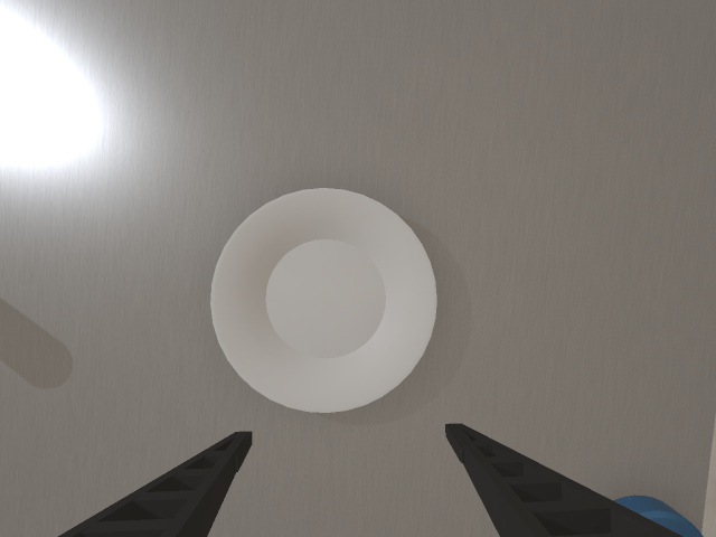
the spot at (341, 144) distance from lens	26.1 cm.
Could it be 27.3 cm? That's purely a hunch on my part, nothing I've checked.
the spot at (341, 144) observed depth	26.1 cm.
